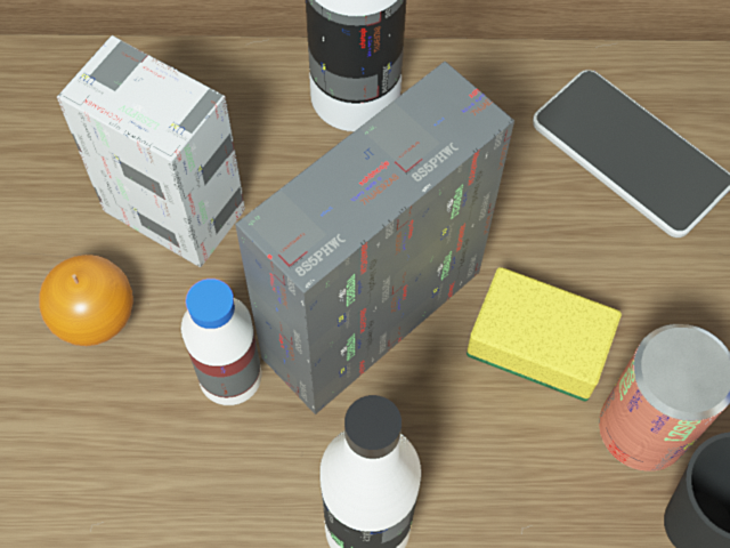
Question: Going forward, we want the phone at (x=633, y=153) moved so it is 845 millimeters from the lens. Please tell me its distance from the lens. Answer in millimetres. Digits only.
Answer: 923

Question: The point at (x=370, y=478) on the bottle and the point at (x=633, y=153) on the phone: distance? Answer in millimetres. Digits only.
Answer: 423

